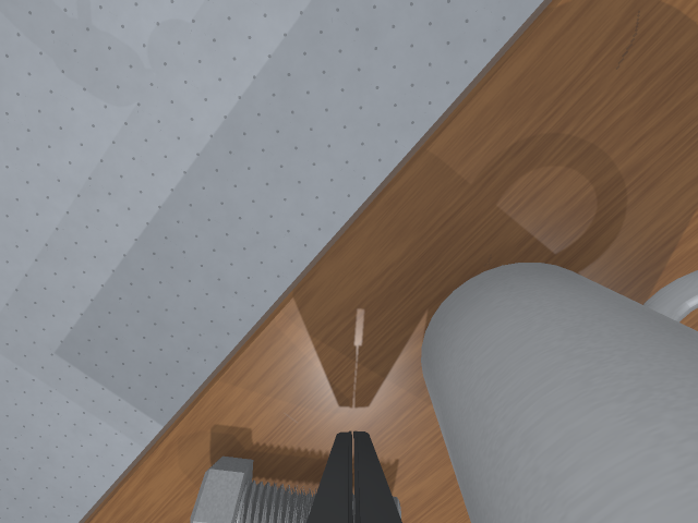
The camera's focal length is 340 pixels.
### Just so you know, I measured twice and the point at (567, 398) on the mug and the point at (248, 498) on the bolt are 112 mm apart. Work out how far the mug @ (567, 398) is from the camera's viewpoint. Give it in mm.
57 mm.

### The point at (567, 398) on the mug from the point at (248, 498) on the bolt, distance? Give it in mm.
112 mm.

